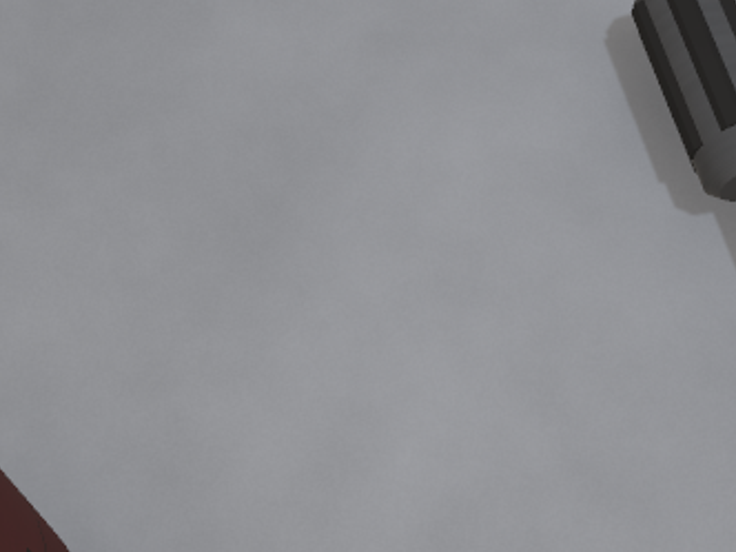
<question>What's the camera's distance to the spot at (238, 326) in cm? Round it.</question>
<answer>Roughly 30 centimeters from the viewpoint.</answer>
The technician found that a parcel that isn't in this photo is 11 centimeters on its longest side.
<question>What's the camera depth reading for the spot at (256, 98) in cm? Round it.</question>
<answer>It's about 32 centimeters away.</answer>
